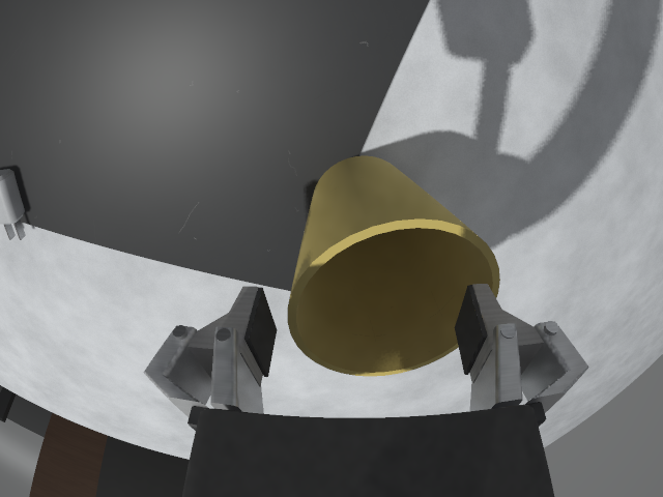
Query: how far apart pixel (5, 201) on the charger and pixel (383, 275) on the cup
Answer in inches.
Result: ~9.6 inches
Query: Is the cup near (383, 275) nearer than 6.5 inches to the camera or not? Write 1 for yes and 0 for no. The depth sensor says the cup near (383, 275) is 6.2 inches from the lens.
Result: 1
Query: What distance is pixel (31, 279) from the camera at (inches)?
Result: ~7 inches
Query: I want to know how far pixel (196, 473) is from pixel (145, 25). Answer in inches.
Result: ~6.3 inches
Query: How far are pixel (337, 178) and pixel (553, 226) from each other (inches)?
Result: ~6.3 inches
